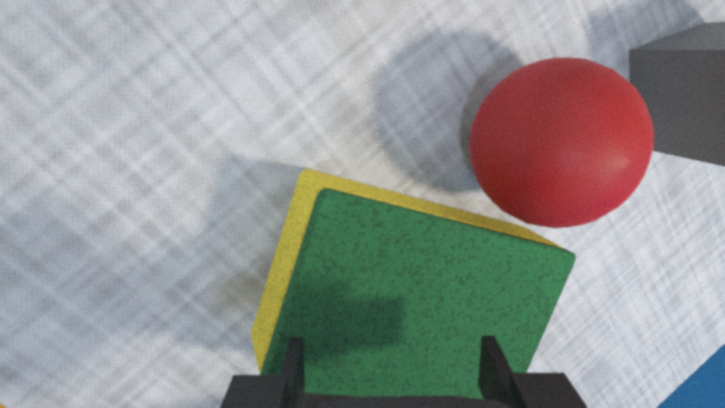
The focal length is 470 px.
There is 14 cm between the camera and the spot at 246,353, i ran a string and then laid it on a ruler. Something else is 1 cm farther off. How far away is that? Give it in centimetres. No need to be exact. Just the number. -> 15
